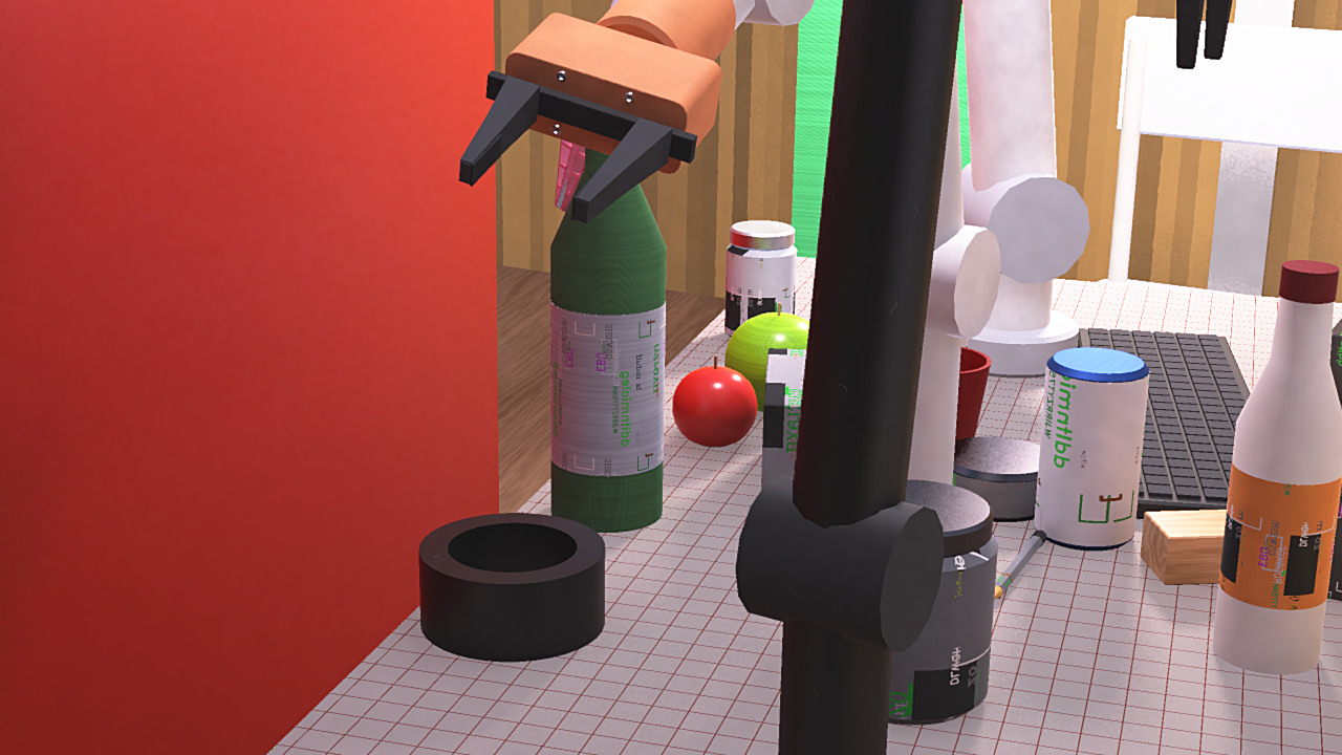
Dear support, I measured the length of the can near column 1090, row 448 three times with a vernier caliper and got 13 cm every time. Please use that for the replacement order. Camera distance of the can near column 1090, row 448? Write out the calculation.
True size ≈ 13.0 cm, as given
Opposite edges: (1081, 550), (1099, 348)
Size in the image = √((1099 − 1081)² + (550 − 348)²) = 203 px
Focal length ≈ 1940 px
Depth = focal length × true size / size in the image = 1940 × 13.0 / 203 = 124.2 cm
